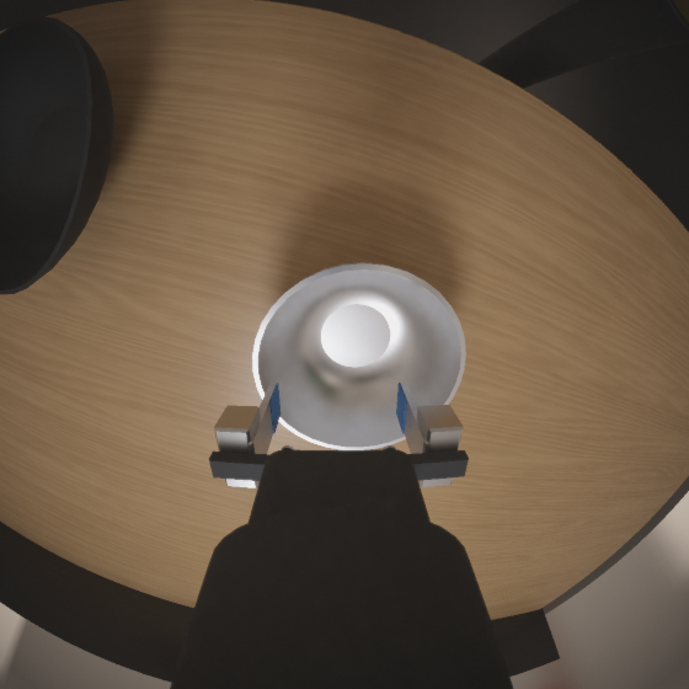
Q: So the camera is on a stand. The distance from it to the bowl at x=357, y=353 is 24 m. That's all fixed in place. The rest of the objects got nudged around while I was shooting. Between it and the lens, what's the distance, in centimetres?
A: I think there's been a mix-up: it looks like 23.7 cm, not 24 m.
